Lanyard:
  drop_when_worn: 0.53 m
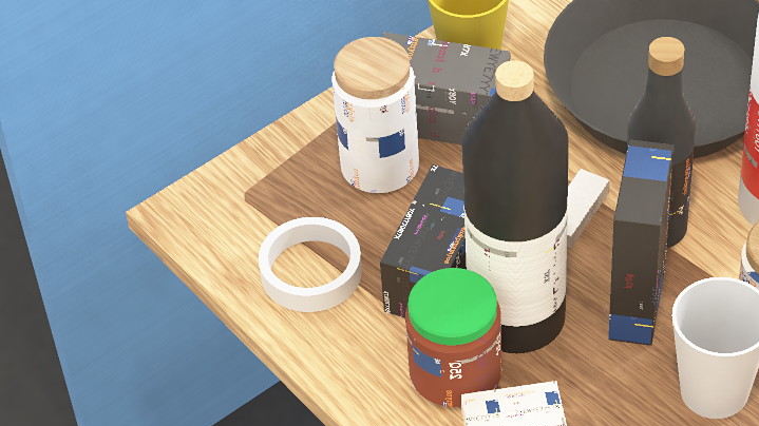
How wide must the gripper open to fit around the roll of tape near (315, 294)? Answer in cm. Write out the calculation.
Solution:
Distance from the camera ≈ 202.3 cm
Edge pixels: (259, 264), (361, 264)
Size in the image = 361 - 259 = 102 px
Focal length ≈ 2220 px
Real size = distance from the camera × size in the image / focal length = 202.3 × 102 / 2220 = 9.3 cm
